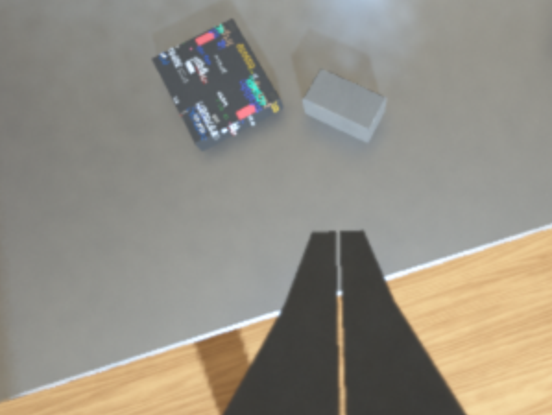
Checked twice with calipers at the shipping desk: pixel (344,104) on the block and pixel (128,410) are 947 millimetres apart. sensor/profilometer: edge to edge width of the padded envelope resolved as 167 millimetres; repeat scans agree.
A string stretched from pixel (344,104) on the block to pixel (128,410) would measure 947 millimetres.
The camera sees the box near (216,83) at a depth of 383 millimetres.
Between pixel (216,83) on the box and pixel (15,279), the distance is 218 millimetres.
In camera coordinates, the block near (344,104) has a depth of 349 millimetres.
